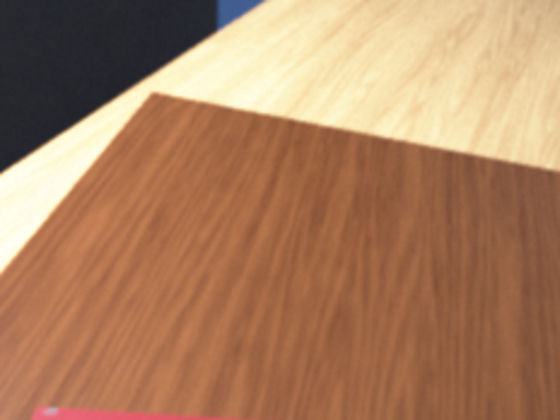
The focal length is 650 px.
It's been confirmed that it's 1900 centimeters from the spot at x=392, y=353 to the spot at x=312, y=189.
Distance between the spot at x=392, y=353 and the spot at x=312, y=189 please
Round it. I think there's been a mix-up: it looks like 12 centimeters, not 1900 centimeters.
